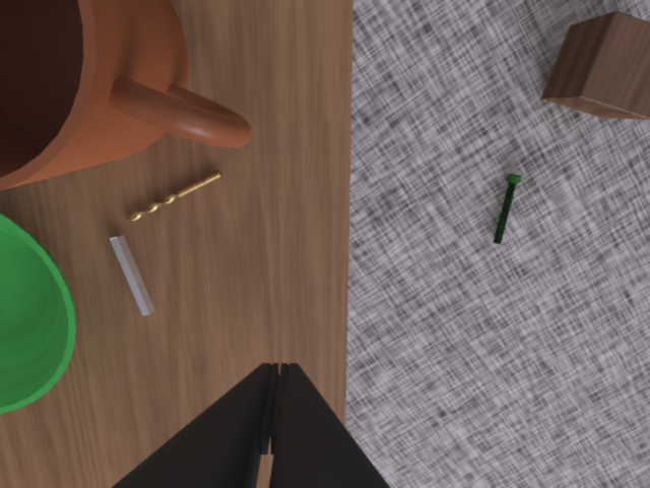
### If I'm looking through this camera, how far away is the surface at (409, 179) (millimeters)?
The camera is 205 millimeters from the surface at (409, 179).

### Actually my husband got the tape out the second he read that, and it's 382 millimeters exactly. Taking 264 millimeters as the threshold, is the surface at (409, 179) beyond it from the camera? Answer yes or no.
Yes

